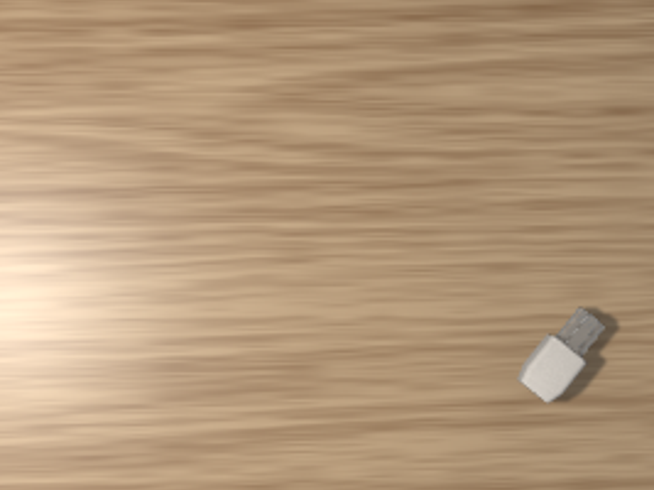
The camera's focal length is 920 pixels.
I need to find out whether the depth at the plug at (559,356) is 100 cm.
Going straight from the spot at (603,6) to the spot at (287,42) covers 12.1 cm.
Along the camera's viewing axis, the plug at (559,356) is 33.1 cm out.
